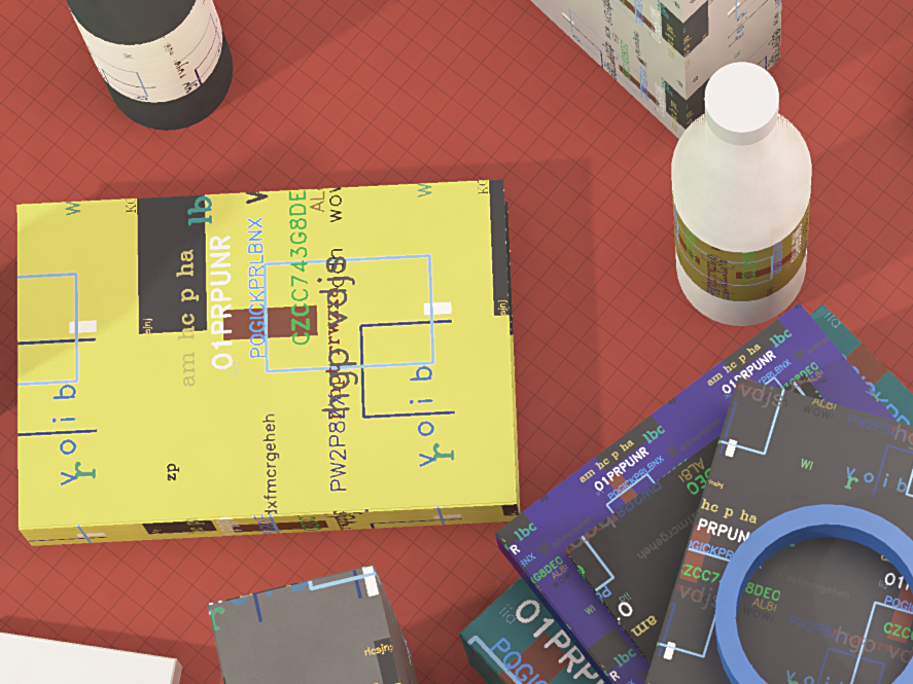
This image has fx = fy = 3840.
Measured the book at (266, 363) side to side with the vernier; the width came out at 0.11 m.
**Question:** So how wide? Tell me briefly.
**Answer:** 0.11 m wide.

